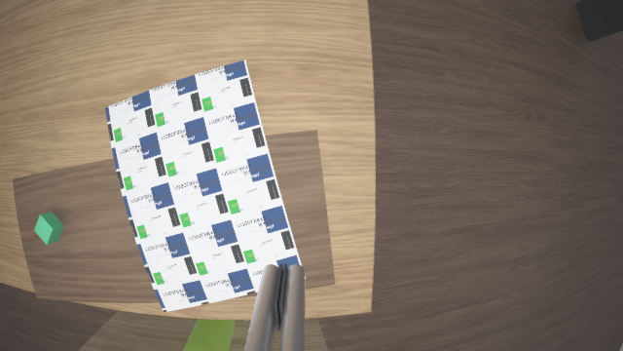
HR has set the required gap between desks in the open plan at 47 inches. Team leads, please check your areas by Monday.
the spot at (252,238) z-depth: 14.1 inches
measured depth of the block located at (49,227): 11.4 inches
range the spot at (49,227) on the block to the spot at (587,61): 117.9 inches
